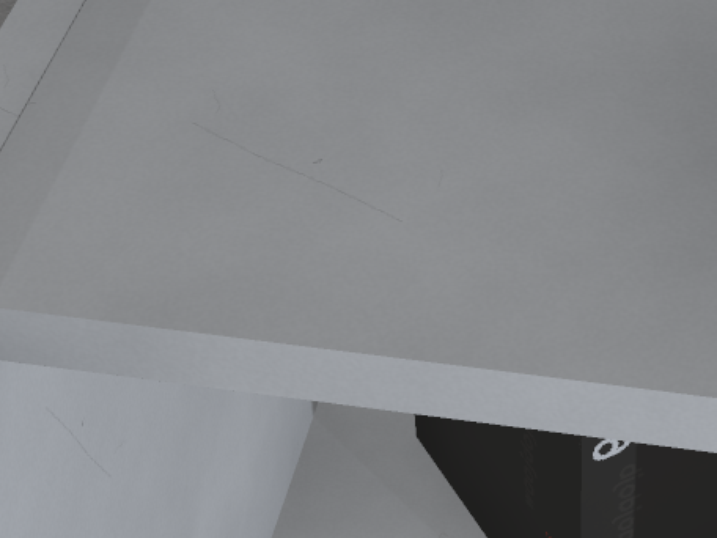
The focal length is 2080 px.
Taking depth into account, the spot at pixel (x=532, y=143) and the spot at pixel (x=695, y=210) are 2.9 centimetres apart.
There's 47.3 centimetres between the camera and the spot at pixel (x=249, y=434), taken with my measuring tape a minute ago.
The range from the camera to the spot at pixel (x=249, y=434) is 47.3 centimetres.
